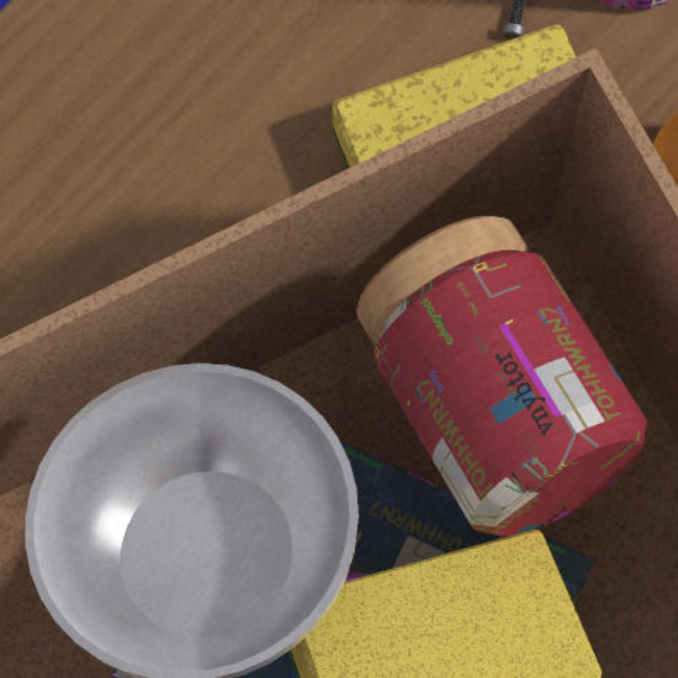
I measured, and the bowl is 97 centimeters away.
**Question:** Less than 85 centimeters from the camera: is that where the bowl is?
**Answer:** No.

